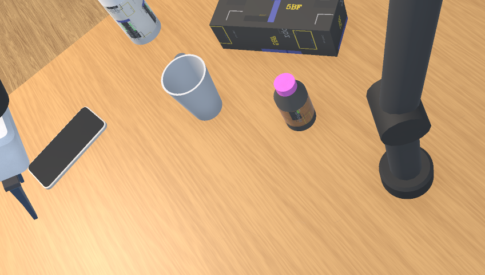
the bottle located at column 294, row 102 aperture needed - 4.6 centimetres
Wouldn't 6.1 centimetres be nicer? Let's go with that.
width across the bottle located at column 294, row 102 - 4.6 centimetres
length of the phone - 15.1 centimetres
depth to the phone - 91.4 centimetres
